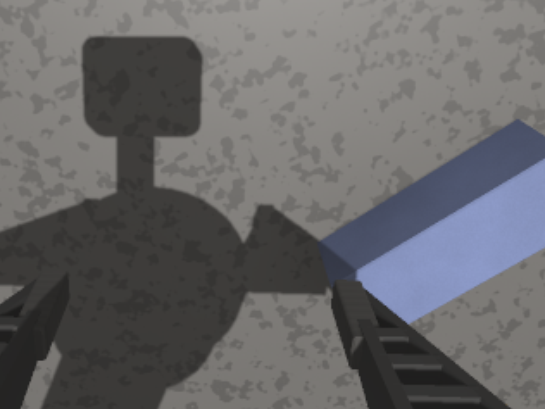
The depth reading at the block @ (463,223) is 9.4in.
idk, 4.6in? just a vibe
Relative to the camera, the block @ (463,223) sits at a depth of 9.4in.
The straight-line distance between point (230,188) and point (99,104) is 2.6in.
